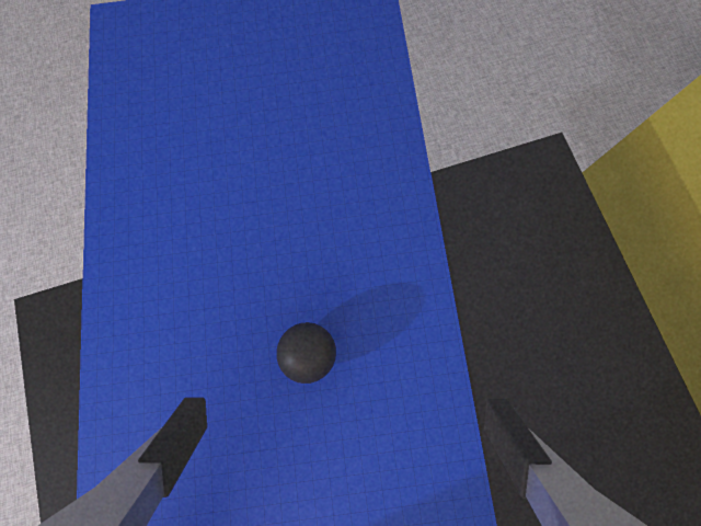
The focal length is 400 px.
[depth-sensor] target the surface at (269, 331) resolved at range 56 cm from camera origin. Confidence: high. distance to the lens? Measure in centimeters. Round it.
56 cm
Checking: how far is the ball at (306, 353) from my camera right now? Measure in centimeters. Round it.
about 48 cm
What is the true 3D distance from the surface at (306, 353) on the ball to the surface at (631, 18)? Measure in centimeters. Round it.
about 228 cm
